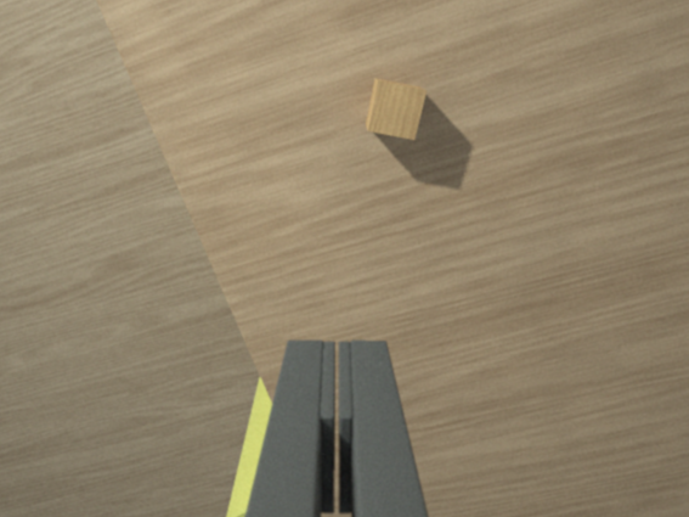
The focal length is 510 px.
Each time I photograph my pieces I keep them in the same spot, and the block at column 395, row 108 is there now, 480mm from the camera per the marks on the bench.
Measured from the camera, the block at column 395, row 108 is 480mm away.
